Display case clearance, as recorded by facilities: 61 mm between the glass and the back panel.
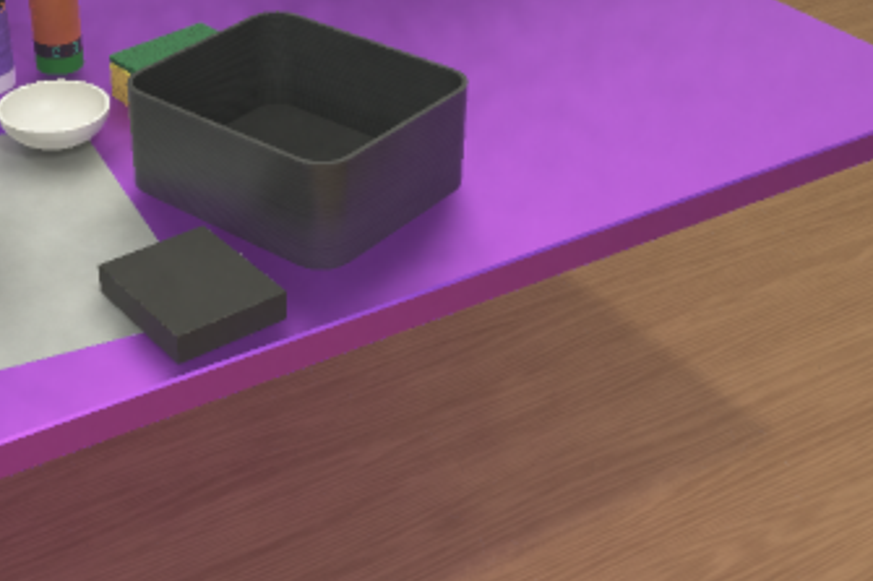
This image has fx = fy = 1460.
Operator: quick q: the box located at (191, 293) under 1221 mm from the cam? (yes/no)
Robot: yes
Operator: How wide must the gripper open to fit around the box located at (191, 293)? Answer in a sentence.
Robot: Edge to edge, the box located at (191, 293) spans 89 mm.
